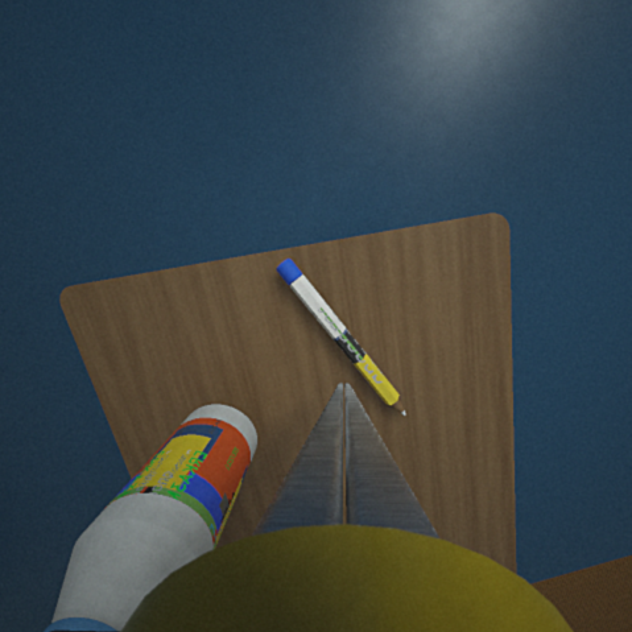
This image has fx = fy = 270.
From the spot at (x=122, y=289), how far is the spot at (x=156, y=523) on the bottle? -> about 132 mm
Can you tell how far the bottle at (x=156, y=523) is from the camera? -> about 114 mm
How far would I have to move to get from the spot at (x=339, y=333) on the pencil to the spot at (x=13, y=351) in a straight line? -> about 222 mm
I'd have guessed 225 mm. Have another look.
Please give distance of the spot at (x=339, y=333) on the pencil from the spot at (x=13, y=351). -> about 222 mm
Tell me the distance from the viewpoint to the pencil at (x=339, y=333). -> about 162 mm
